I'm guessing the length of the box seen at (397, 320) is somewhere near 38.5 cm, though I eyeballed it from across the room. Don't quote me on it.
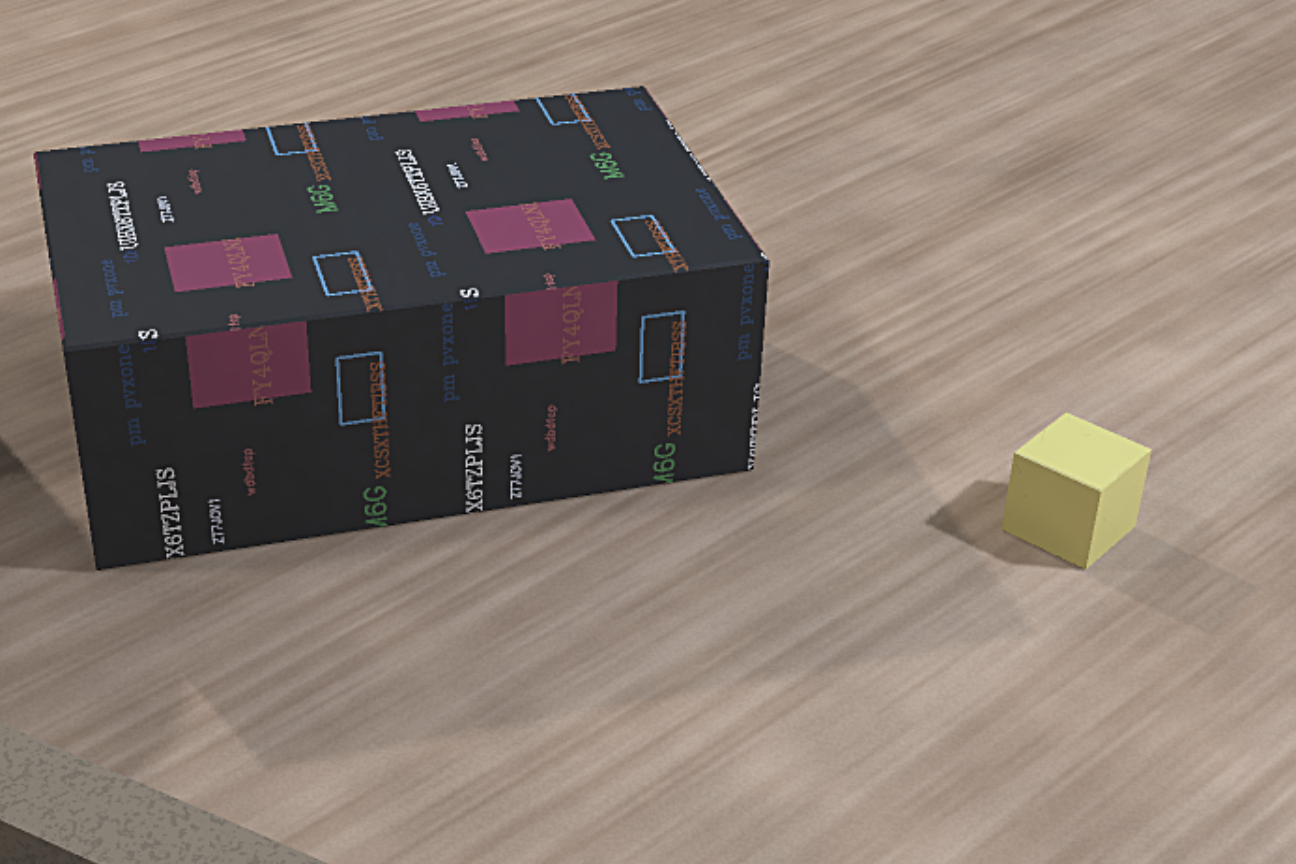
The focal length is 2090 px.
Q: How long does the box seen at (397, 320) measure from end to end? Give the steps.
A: Distance from the camera: about 46.6 cm
Edge pixels: (66, 361), (763, 256)
Size in pixels = sqrt((763 - 66)^2 + (361 - 256)^2) = 705 px
True size = distance from the camera * size in pixels / focal length = 46.6 * 705 / 2090 = 15.7 cm
